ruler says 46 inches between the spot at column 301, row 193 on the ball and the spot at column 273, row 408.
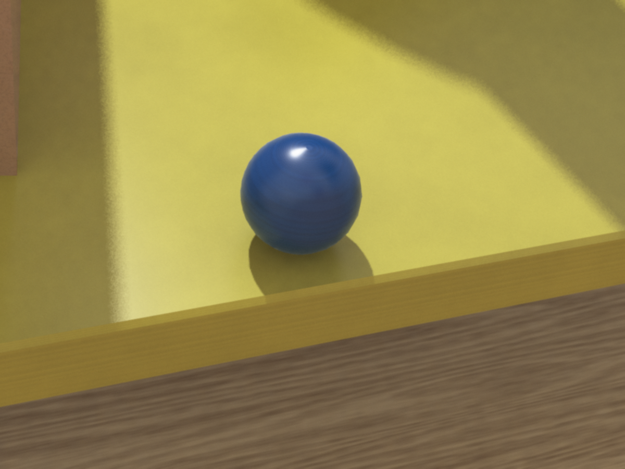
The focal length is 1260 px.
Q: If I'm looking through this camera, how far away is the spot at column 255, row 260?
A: About 16.3 inches
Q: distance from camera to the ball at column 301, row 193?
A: About 15.4 inches
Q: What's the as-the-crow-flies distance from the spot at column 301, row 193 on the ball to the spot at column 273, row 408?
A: 46 inches
